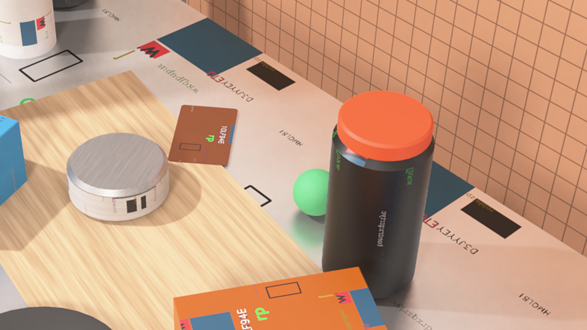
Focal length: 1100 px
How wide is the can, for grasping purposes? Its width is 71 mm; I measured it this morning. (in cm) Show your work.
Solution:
True span = 7.1 cm (your figure)
Answer: 7.1 cm
